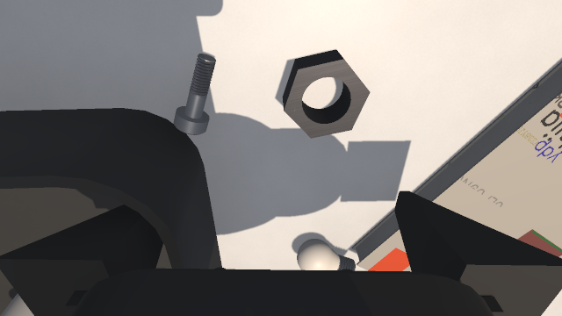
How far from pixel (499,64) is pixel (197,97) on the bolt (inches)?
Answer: approx. 5.4 inches
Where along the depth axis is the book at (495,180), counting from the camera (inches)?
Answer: approx. 6.2 inches
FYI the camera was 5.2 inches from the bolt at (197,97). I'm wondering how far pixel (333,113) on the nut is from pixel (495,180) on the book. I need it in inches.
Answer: approx. 3.7 inches
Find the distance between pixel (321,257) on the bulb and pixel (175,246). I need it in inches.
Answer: approx. 3.7 inches
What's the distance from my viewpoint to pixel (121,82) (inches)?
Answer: approx. 5.5 inches
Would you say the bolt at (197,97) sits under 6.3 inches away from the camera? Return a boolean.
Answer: true
